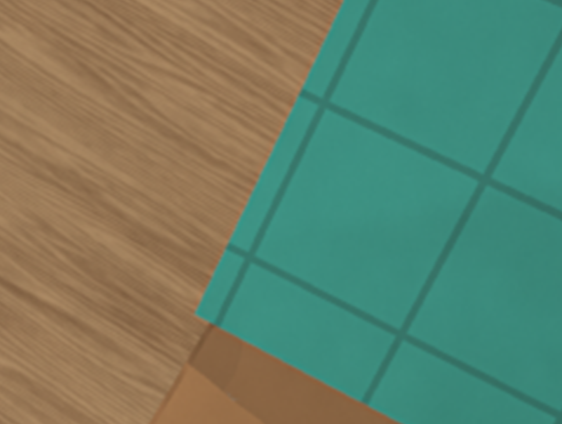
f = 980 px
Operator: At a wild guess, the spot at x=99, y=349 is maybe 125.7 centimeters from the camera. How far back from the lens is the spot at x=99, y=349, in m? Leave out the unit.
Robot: 1.171
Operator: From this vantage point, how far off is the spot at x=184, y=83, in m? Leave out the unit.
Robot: 1.129
